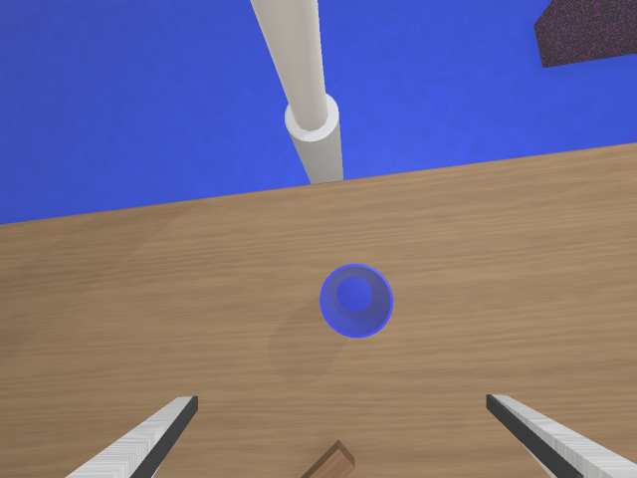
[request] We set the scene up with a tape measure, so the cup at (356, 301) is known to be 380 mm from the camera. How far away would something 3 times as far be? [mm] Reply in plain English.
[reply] That comes to 1140 mm.
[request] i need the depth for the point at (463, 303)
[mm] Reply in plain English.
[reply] The camera is 369 mm from the point at (463, 303).
